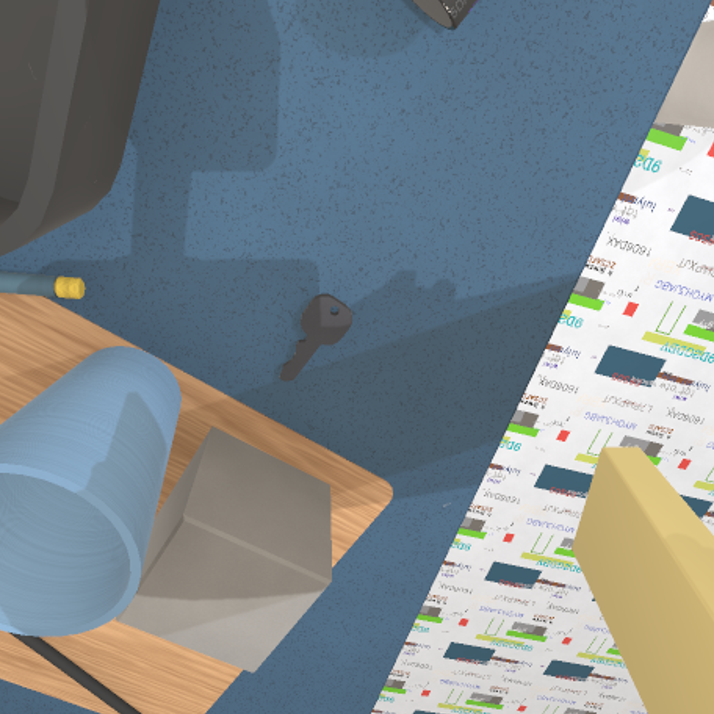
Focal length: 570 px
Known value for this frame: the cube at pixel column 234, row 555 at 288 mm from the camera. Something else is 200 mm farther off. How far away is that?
488 mm

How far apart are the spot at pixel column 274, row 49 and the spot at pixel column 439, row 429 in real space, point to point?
230 mm

